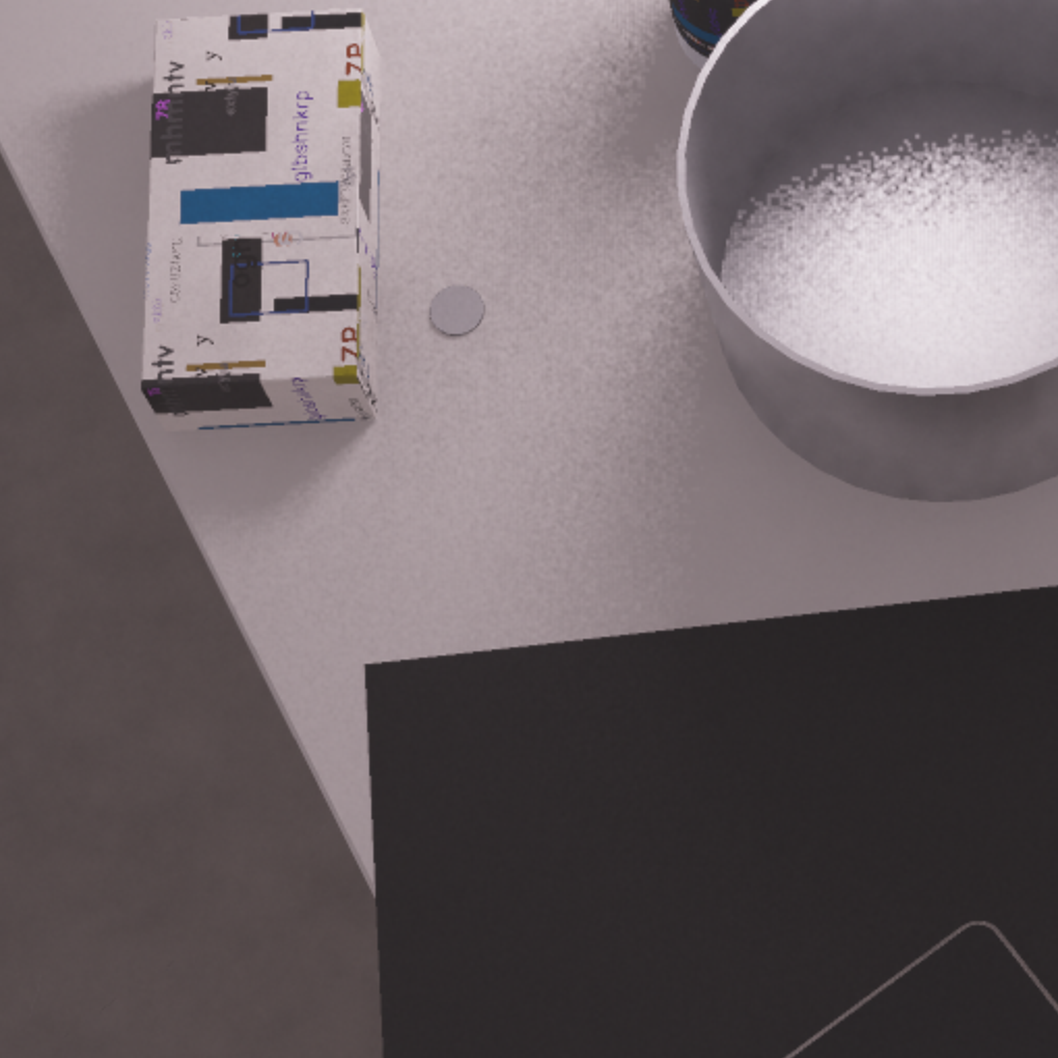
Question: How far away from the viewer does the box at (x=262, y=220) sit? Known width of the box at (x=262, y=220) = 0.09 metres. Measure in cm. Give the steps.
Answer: True size ~ 9.0 cm, as given
Edge pixels: (148, 218), (378, 221)
Apparent size = sqrt((378 - 148)**2 + (221 - 218)**2) = 230 px
Focal length ~ 3740 px
Distance = focal length * true size / apparent size = 3740 * 9.0 / 230 = 146.3 cm
